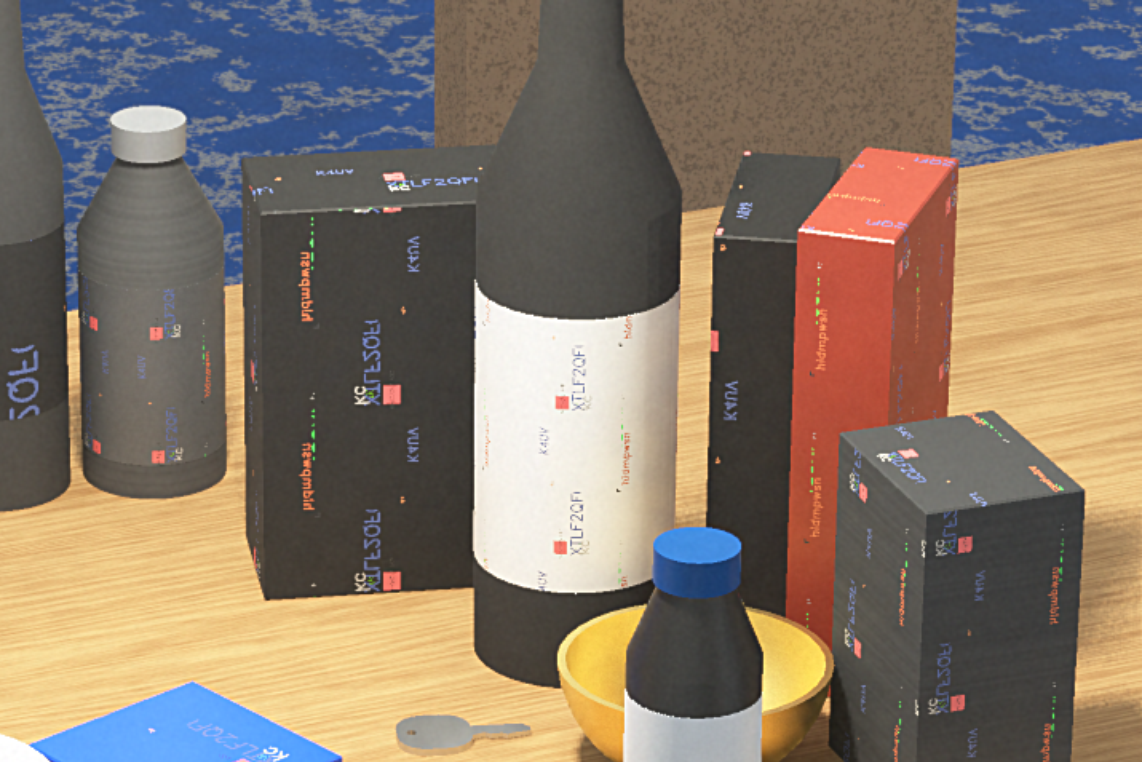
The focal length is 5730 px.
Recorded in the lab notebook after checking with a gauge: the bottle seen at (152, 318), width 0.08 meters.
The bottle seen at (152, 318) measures 0.08 meters across.
